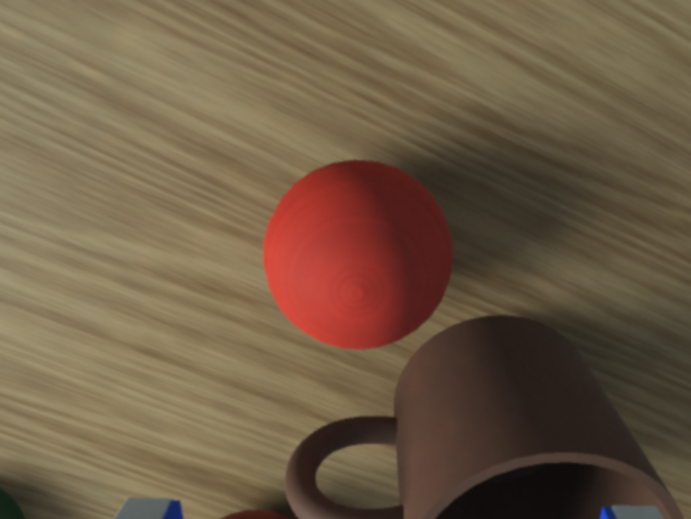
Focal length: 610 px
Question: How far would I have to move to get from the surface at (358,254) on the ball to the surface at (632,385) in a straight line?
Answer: around 141mm

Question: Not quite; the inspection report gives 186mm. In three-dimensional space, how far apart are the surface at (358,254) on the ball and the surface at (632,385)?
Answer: 186mm

